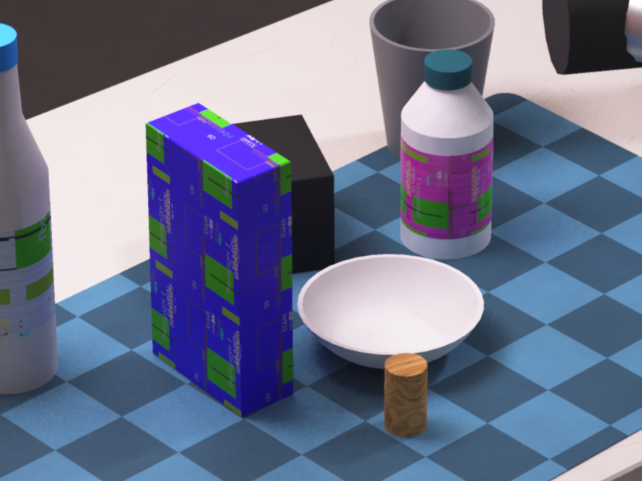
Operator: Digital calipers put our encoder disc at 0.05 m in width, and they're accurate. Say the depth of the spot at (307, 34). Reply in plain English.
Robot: 2.75 m from the camera.
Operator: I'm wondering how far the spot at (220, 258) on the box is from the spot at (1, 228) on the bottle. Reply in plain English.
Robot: About 0.13 m apart.
